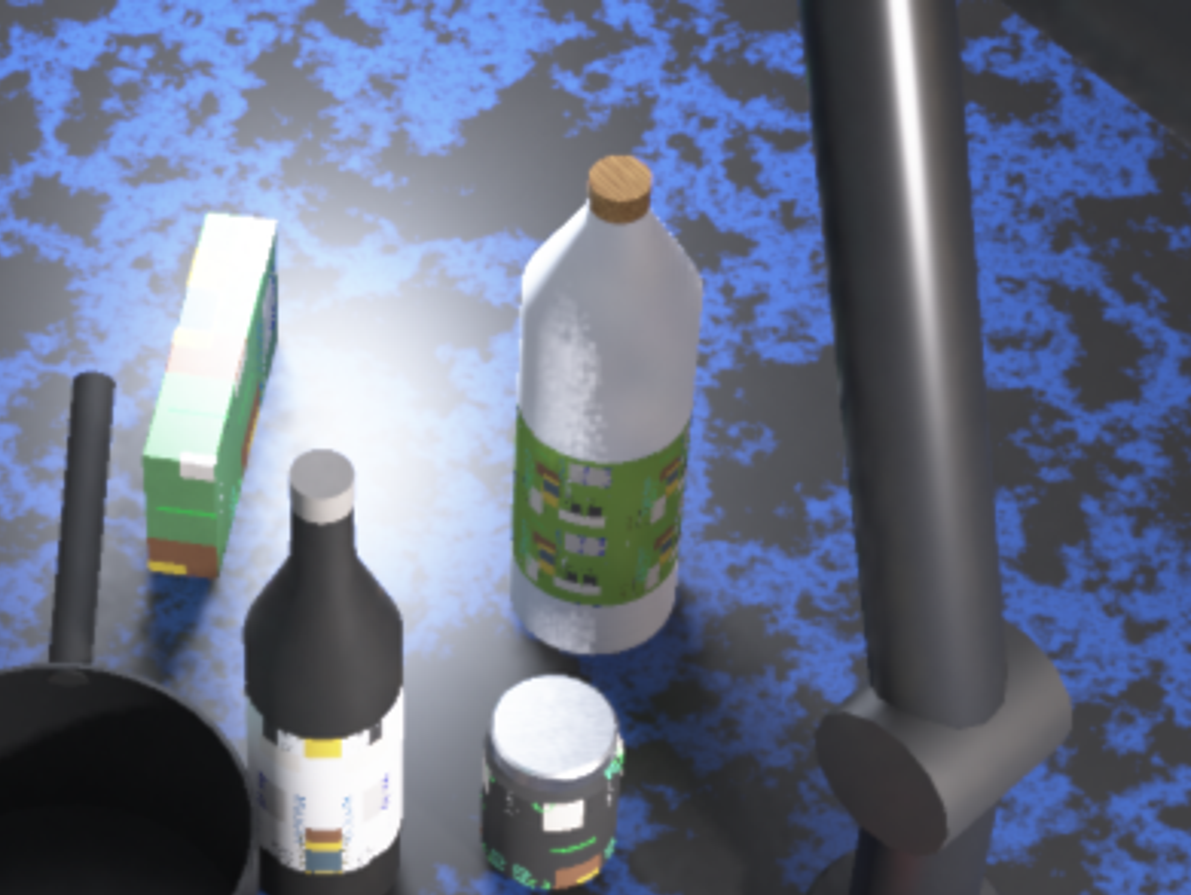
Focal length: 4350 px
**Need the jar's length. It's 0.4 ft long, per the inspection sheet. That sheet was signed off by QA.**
0.4 ft

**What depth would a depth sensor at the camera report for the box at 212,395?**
roughly 8.3 ft

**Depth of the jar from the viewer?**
roughly 7.8 ft

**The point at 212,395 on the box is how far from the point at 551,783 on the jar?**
roughly 1.1 ft

